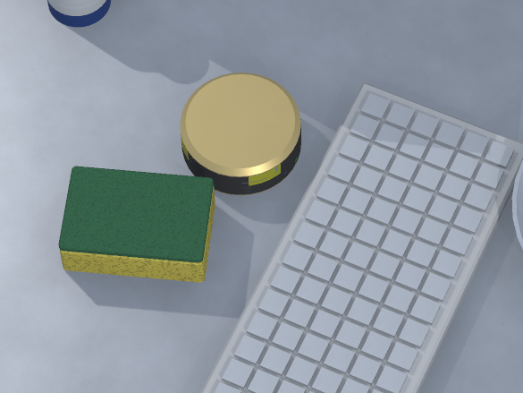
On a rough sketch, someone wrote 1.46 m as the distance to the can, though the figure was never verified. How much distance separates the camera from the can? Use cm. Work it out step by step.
Actual size ≈ 8.4 cm
Edges: (181, 133), (300, 133)
Apparent size = 300 - 181 = 119 px
Focal length ≈ 2350 px
Distance from the camera = focal length × actual size / apparent size = 2350 × 8.4 / 119 = 165.9 cm
